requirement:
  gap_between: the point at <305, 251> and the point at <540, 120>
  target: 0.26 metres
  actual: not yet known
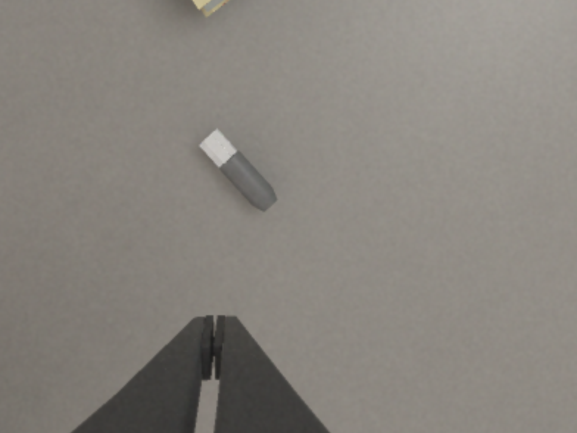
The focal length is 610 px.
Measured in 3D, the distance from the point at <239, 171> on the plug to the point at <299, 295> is 0.075 metres.
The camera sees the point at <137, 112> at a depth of 0.305 metres.
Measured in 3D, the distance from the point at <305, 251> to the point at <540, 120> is 0.131 metres.
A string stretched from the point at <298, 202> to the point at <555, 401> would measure 0.176 metres.
